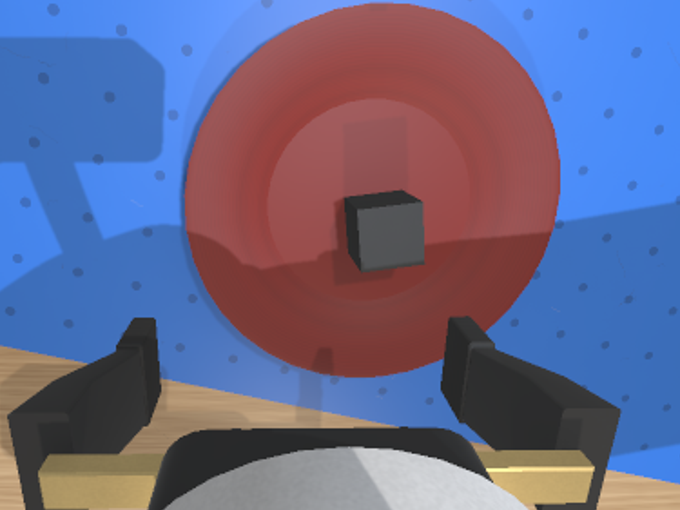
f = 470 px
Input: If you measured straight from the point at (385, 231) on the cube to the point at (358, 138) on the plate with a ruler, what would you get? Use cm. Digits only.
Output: 5.2
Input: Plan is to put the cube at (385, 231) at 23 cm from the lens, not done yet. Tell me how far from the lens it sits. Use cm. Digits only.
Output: 22.9
